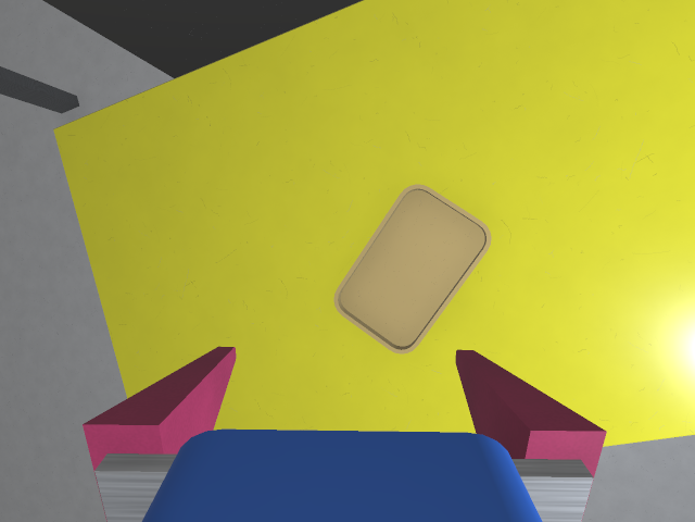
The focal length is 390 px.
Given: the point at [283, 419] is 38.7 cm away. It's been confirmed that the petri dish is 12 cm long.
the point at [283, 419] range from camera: 38.7 cm
